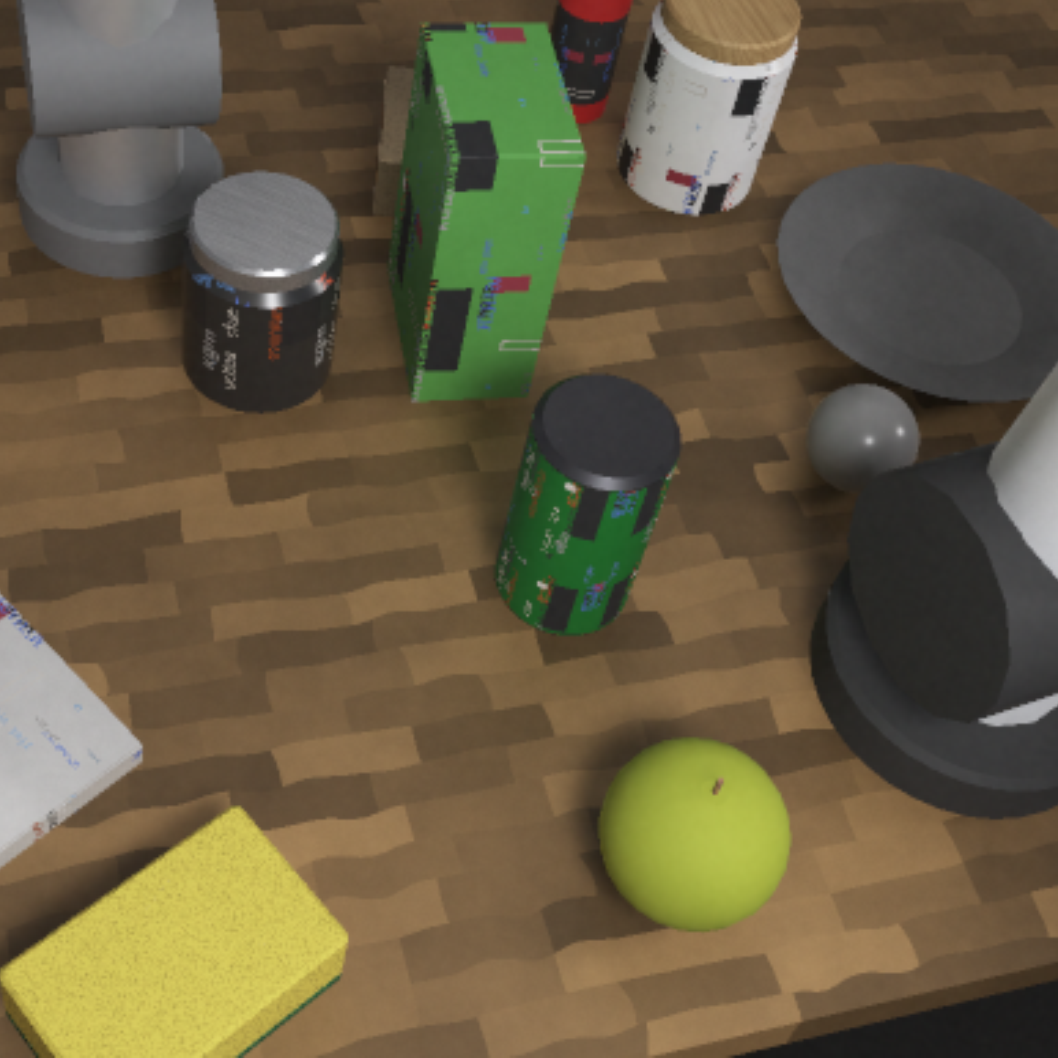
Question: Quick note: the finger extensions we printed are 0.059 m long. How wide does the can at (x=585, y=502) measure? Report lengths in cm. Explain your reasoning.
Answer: Distance from the camera ~ 75.2 cm
Edge pixels: (516, 482), (651, 527)
Size in pixels = sqrt((651 - 516)**2 + (527 - 482)**2) = 142 px
Focal length ~ 1710 px
True size = distance from the camera * size in pixels / focal length = 75.2 * 142 / 1710 = 6.2 cm
